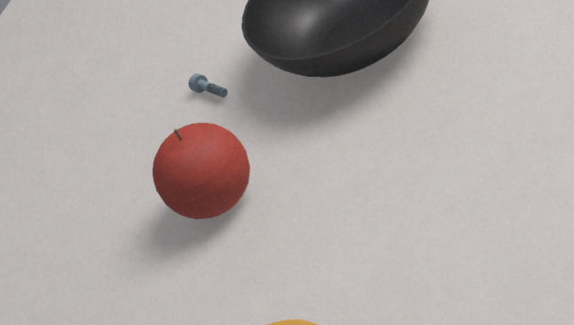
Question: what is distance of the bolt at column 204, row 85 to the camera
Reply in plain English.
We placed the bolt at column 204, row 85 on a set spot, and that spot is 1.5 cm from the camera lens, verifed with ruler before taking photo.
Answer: Roughly 1.47 m. The 1.5 cm figure must have the wrong number or unit.

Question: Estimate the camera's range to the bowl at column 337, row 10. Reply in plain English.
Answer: That's 1.48 m.

